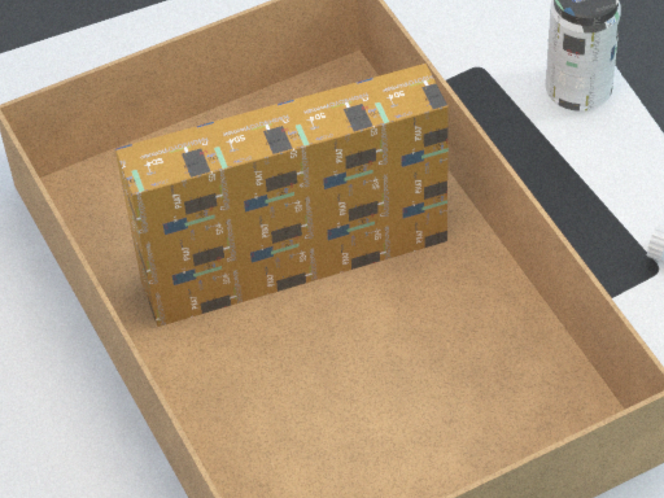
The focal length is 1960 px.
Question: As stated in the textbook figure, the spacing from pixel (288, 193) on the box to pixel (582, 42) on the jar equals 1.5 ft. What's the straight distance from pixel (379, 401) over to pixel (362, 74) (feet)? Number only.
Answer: 1.7

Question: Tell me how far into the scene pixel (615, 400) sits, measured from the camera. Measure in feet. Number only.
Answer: 7.5

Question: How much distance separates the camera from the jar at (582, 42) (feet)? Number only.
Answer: 8

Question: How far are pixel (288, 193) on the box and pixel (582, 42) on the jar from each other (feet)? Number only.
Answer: 1.5

